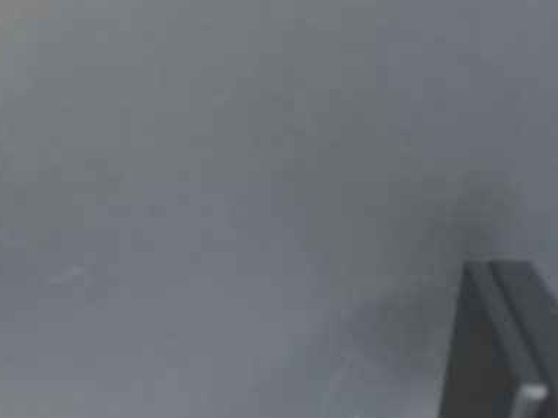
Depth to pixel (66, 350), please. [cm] The depth of pixel (66, 350) is 9.6 cm.
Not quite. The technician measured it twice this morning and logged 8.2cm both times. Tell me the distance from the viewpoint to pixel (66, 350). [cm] The camera is separated from pixel (66, 350) by 8.2 cm.
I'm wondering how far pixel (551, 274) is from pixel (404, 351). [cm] The Euclidean distance from pixel (404, 351) to pixel (551, 274) measures 1.4 cm.
